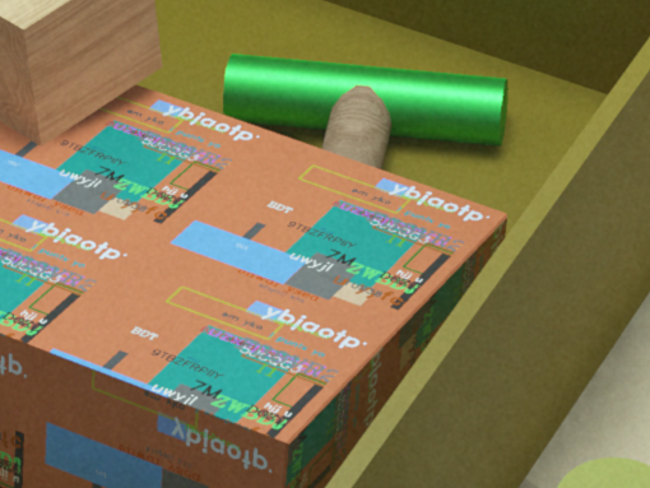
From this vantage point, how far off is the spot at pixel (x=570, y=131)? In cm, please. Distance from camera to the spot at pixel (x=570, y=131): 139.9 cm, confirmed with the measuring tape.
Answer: 139.9 cm
